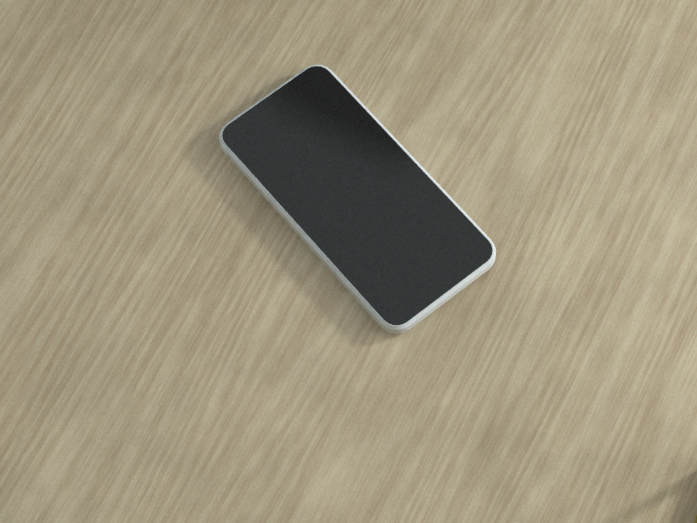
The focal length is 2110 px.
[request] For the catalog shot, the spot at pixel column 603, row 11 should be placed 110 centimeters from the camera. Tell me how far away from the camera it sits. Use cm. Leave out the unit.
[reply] 118.6
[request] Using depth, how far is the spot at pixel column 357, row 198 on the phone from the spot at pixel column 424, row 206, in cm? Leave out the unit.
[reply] 3.6
